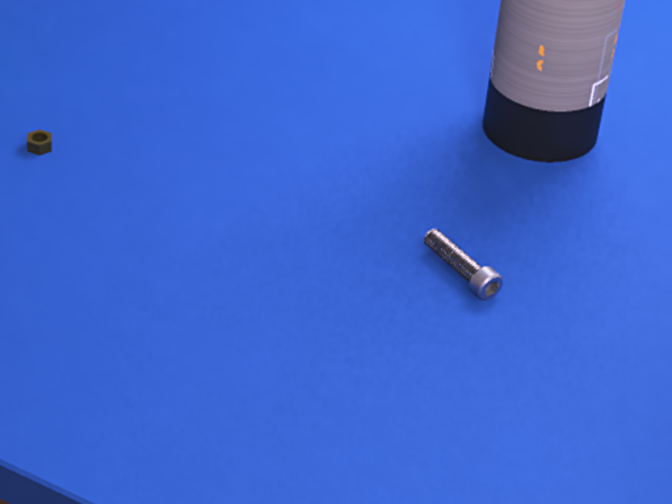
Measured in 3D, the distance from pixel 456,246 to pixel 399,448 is 16.6 cm.
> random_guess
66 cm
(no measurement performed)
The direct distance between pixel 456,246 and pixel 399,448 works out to 16.6 cm.
